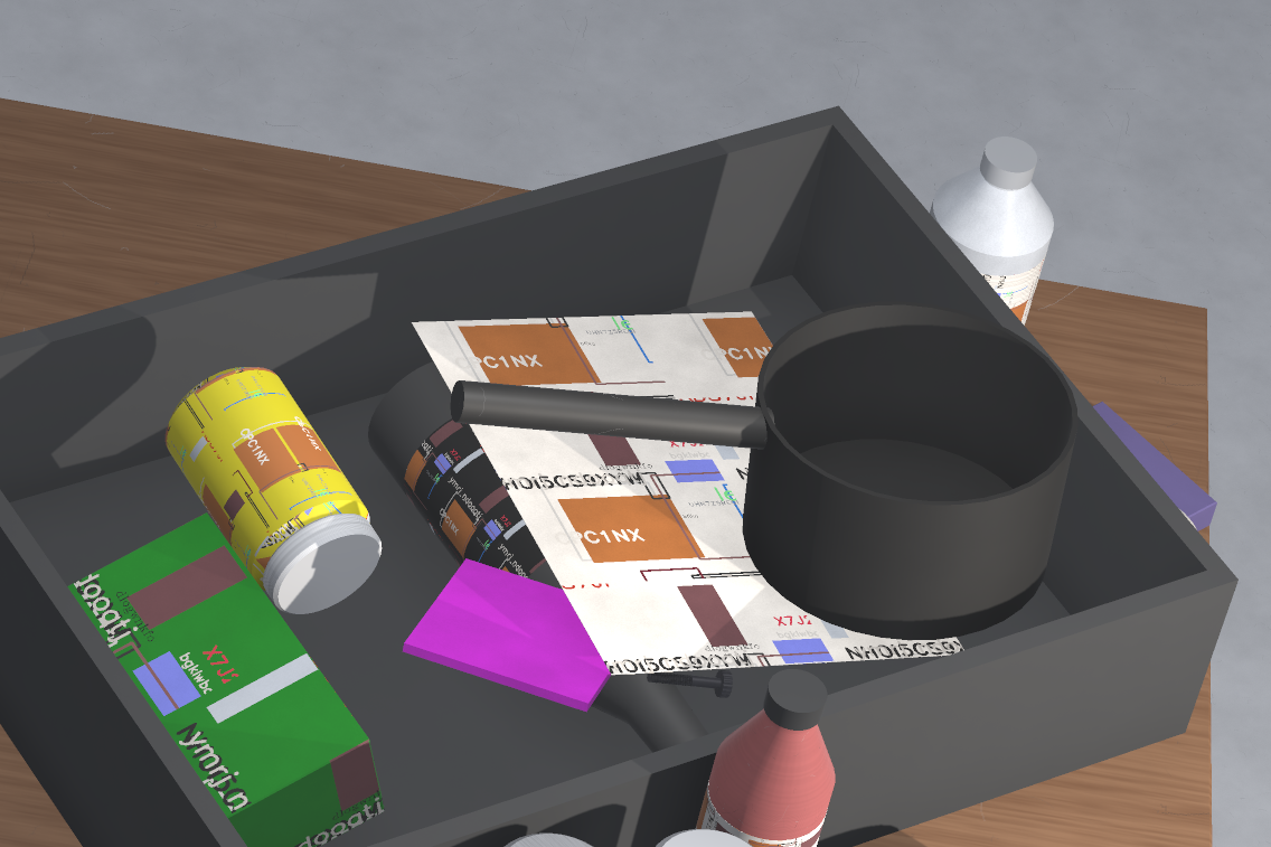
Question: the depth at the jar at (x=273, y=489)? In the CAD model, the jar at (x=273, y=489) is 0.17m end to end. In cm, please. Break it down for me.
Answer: True span = 17.0 cm (your figure)
Endpoints: (201, 381), (345, 597)
Span in the image = sqrt((345 - 201)^2 + (597 - 381)^2) = 260 px
Focal length ≈ 6440 px
Distance from the camera = focal length * true span / span in the image = 6440 * 17.0 / 260 = 421.1 cm
